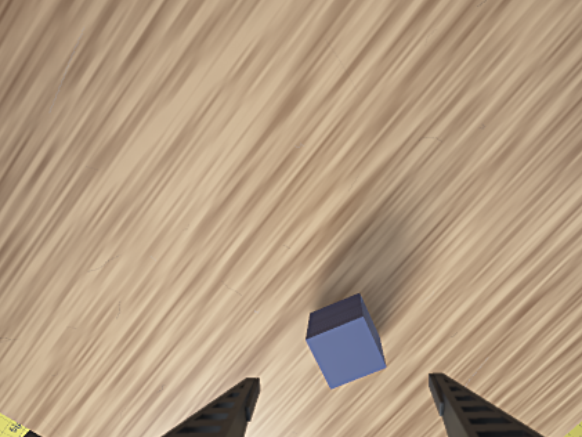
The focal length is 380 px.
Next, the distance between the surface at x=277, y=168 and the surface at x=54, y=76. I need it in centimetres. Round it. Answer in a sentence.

The segment joining the surface at x=277, y=168 and the surface at x=54, y=76 has a length of 13 cm.

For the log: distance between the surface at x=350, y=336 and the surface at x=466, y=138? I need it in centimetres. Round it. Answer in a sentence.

From the surface at x=350, y=336 to the surface at x=466, y=138 it is 14 cm.

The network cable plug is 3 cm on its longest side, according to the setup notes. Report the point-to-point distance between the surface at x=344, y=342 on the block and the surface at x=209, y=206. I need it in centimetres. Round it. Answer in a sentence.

A straight line from the surface at x=344, y=342 on the block to the surface at x=209, y=206 would be 12 cm long.

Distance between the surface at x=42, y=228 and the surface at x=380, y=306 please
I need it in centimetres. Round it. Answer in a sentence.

From the surface at x=42, y=228 to the surface at x=380, y=306 it is 22 cm.

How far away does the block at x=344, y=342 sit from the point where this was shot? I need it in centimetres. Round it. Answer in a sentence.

Measured from the camera, the block at x=344, y=342 is 21 cm away.

